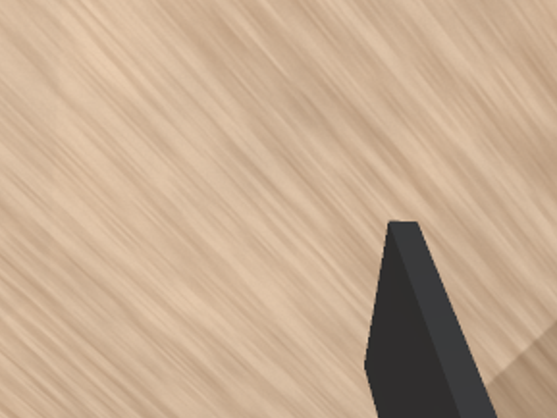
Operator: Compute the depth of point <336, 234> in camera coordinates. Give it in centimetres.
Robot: roughly 34 centimetres
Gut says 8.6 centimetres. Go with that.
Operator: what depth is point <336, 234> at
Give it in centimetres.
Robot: roughly 34 centimetres
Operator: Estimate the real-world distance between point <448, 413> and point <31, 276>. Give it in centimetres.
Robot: roughly 24.5 centimetres
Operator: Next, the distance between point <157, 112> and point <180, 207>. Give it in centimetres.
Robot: roughly 3.4 centimetres
